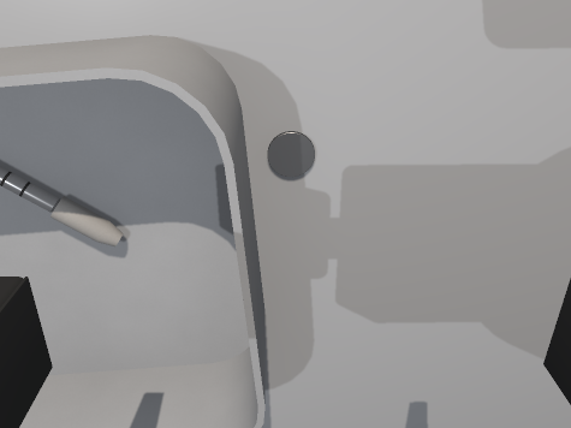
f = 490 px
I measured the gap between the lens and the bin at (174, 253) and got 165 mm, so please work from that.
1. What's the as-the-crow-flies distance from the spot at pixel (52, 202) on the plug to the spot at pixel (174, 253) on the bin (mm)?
41
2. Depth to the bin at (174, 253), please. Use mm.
165
